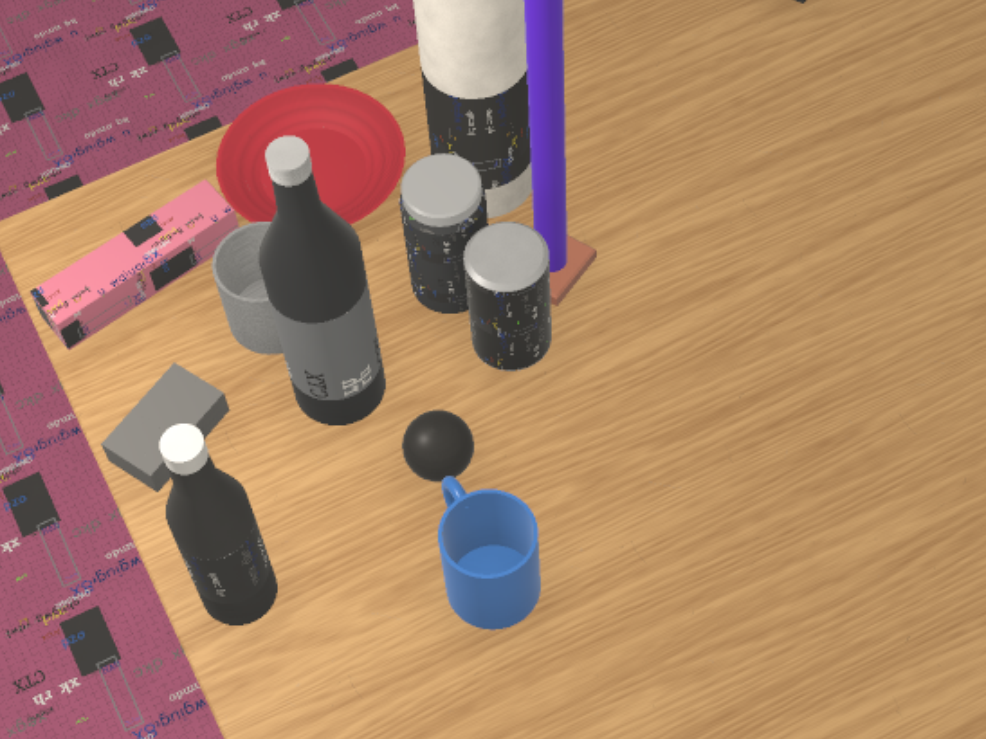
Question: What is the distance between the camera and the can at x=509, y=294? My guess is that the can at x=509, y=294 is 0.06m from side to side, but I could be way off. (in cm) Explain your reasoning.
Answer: Actual span ~ 6.3 cm
Endpoints: (467, 297), (548, 295)
Apparent span = sqrt((548 - 467)**2 + (297 - 295)**2) = 81 px
Focal length ~ 1820 px
Distance from the camera = focal length * actual span / apparent span = 1820 * 6.3 / 81 = 141.6 cm
